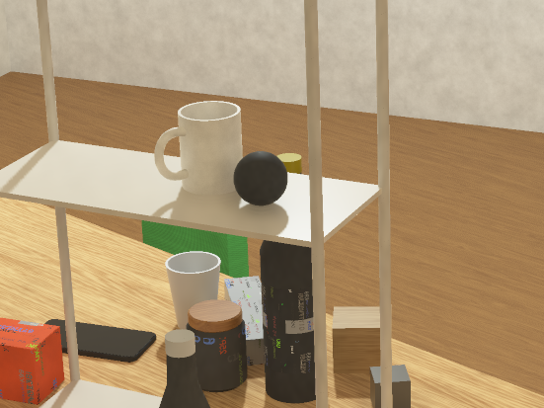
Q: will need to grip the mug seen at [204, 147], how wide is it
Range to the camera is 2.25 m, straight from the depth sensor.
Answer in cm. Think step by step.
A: Distance from the camera ≈ 225.0 cm (given)
Edge pixels: (155, 147), (241, 147)
Size in pixels = 241 − 155 = 86 px
Focal length ≈ 1660 px
Actual size = distance from the camera × size in pixels / focal length = 225.0 × 86 / 1660 = 11.7 cm
